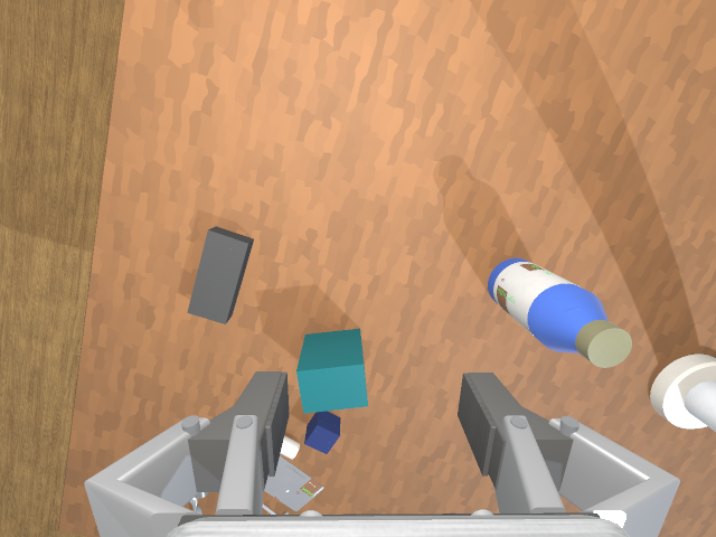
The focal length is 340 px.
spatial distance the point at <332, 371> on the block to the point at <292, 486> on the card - 226 millimeters.
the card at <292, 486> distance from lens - 424 millimeters.
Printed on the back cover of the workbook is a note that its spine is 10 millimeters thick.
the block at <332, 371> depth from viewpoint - 301 millimeters.
